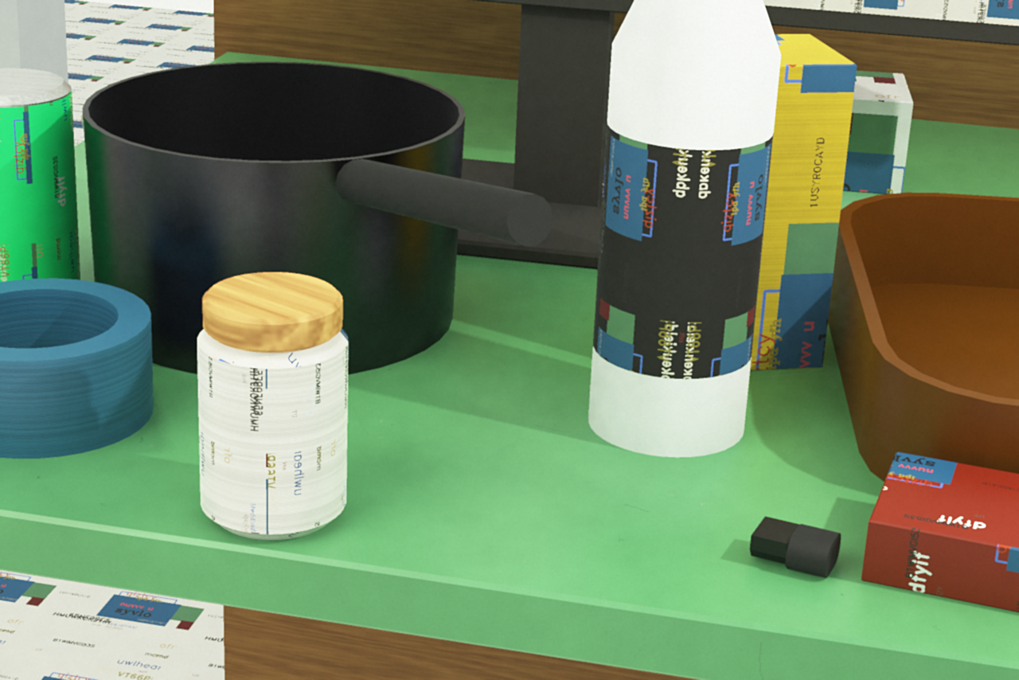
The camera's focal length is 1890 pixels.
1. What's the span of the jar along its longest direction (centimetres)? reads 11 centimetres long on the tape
11
